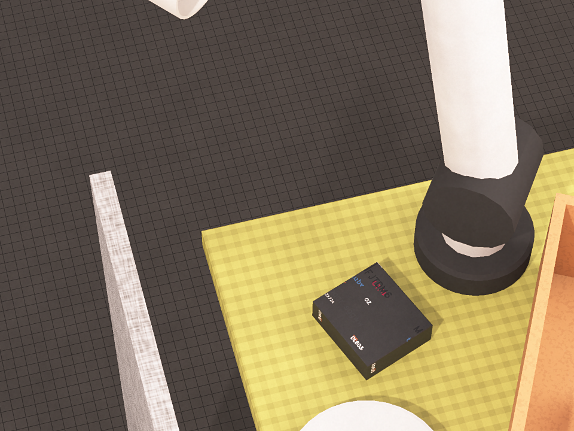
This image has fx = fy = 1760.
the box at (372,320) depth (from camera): 1.64 m
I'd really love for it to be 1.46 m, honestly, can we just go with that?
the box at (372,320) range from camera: 1.64 m
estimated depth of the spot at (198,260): 2.66 m
